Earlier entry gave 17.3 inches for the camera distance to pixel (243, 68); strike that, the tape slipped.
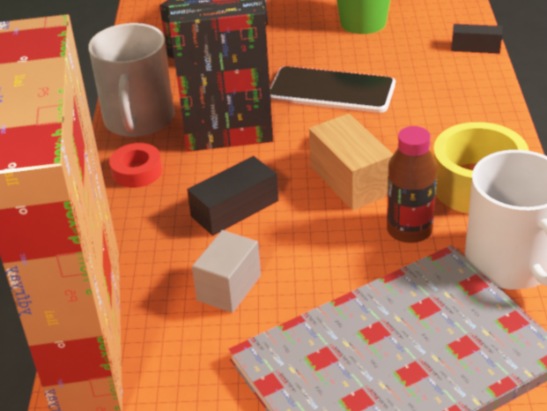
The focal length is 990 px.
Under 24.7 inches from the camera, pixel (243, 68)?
No

